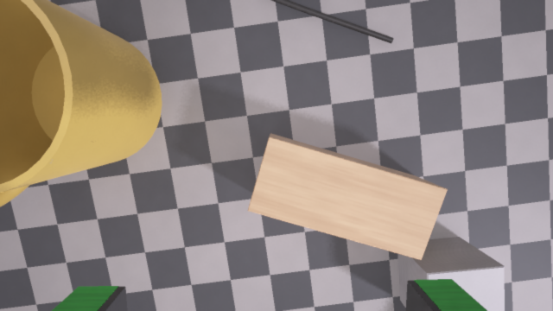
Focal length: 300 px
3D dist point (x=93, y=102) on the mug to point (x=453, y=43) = 8.2 inches.
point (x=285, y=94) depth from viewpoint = 7.8 inches.
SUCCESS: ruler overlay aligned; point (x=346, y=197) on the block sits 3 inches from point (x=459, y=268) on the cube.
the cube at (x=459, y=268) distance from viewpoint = 6.7 inches.
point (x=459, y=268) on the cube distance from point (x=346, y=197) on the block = 3 inches.
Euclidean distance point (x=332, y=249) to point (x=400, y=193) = 2.8 inches.
